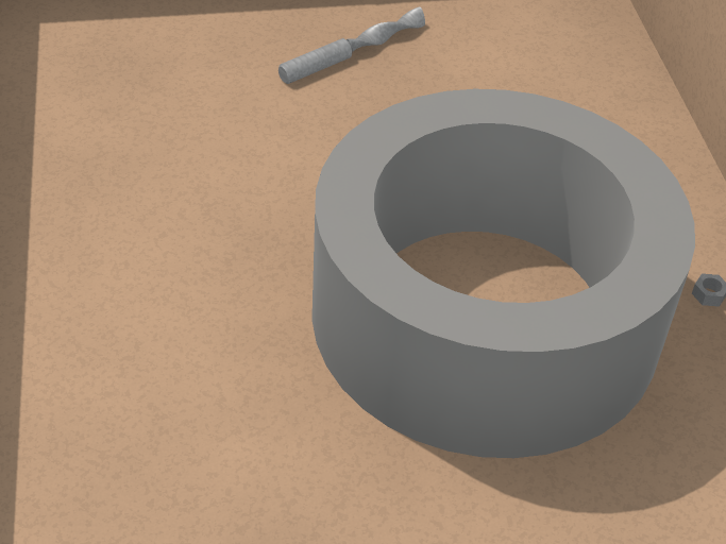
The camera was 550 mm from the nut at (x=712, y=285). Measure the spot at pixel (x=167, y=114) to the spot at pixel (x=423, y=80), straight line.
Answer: 133 mm
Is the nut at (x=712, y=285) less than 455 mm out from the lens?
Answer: no
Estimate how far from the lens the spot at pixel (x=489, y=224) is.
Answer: 566 mm
